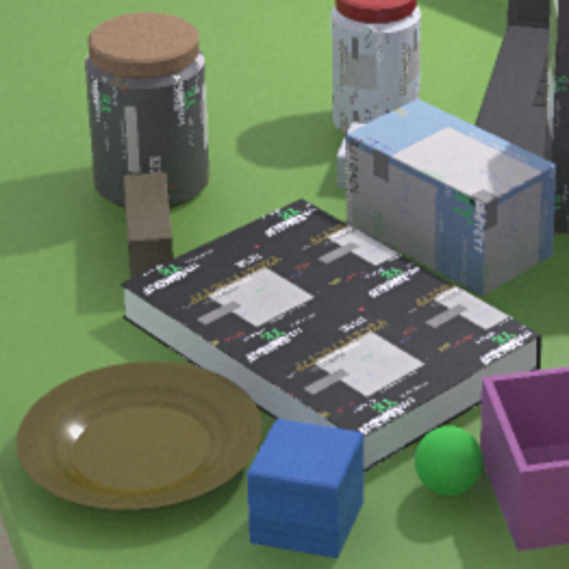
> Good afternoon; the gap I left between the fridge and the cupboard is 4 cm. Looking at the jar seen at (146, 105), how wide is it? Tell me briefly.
Just about 8 cm.
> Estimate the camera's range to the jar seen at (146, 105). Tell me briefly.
Looks like 150 cm.
